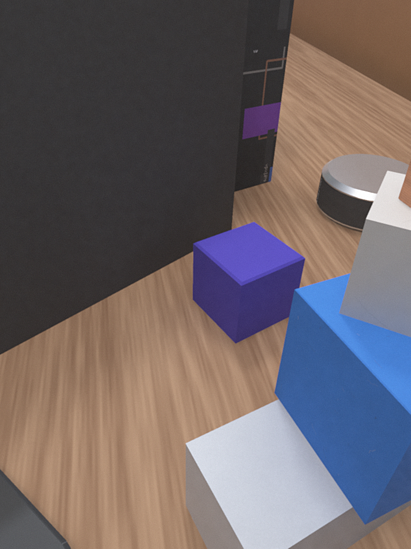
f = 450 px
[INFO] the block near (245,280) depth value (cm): 23.5
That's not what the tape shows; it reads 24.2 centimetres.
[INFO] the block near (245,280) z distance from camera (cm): 24.2
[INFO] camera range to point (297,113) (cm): 60.5
